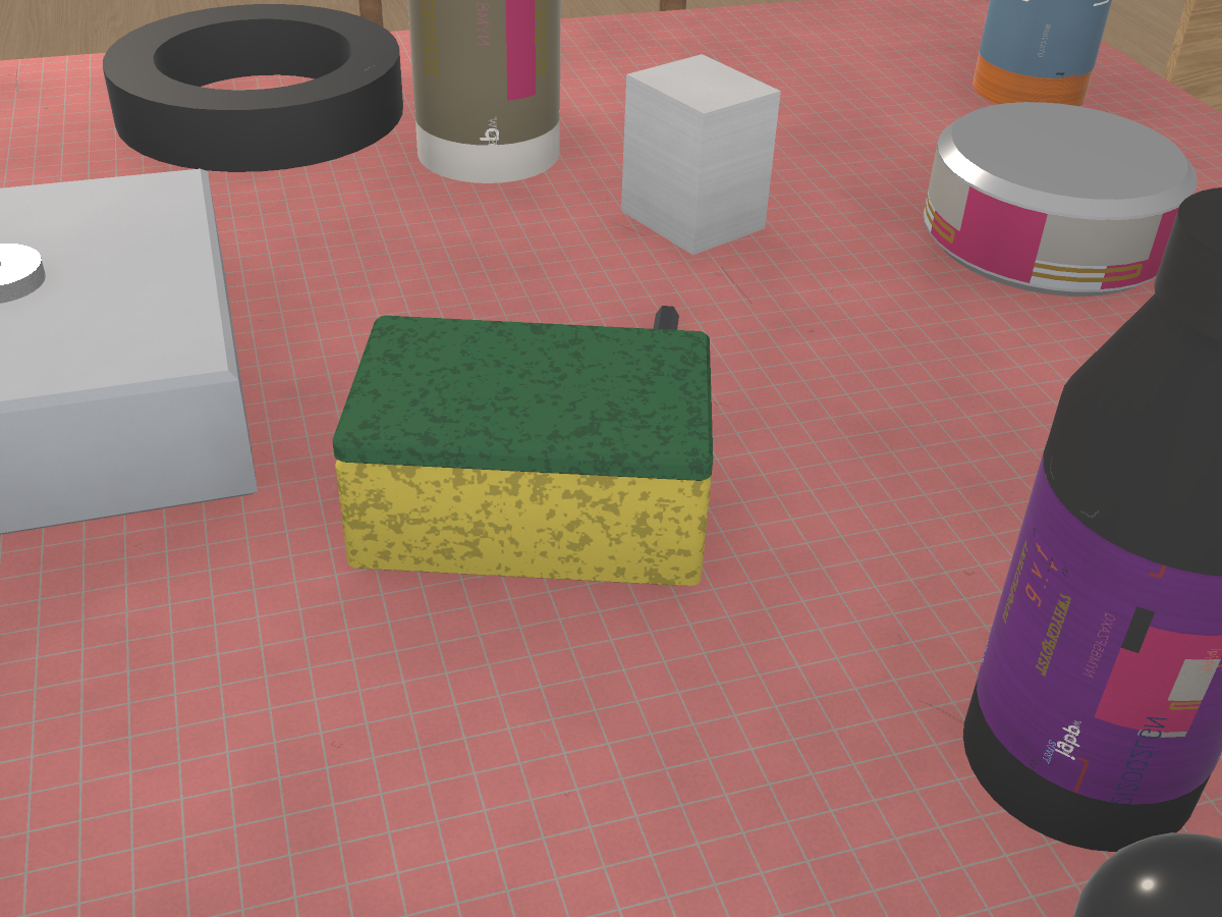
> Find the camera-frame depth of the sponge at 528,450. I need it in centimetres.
28.9 cm
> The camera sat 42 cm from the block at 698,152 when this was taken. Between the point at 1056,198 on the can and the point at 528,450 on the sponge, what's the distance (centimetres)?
21.3 cm
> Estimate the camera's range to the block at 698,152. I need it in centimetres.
42 cm
